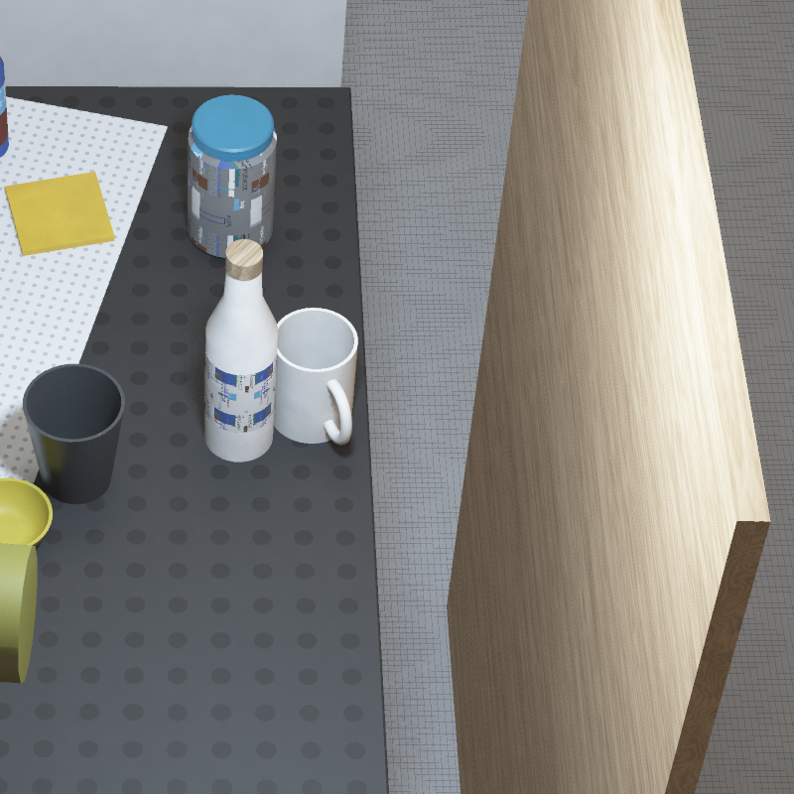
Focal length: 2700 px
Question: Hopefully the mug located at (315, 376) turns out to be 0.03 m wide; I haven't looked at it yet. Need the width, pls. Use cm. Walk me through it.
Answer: Depth: about 229.2 cm
Edge pixels: (276, 373), (354, 378)
Span in pixels = sqrt((354 - 276)^2 + (378 - 373)^2) = 78 px
Actual span = depth * span in pixels / focal length = 229.2 * 78 / 2700 = 6.6 cm
